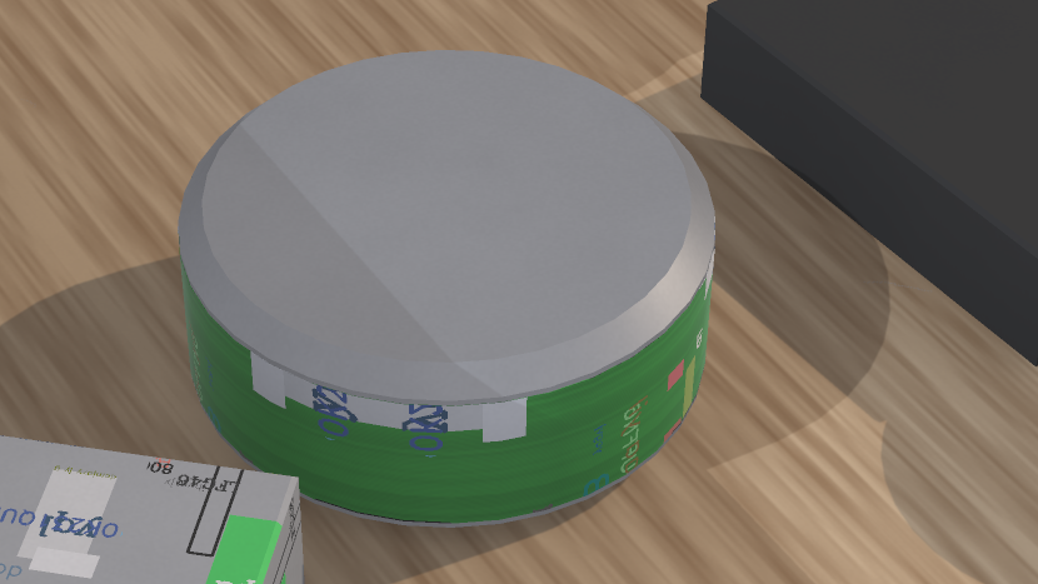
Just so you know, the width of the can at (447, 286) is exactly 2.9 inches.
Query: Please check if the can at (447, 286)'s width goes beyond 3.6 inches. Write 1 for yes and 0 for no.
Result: 0
